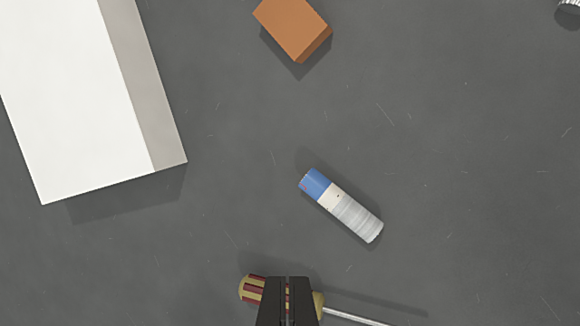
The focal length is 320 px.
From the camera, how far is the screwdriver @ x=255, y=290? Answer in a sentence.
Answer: The screwdriver @ x=255, y=290 sits about 26.1 centimetres away.
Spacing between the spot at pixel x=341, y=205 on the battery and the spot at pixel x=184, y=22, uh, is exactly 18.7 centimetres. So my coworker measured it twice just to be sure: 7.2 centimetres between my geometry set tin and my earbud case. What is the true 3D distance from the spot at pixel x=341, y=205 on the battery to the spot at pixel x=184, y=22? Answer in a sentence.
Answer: I get 18.7 centimetres.
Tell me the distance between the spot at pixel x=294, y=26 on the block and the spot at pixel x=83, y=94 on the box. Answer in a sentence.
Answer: It comes to 17 centimetres.
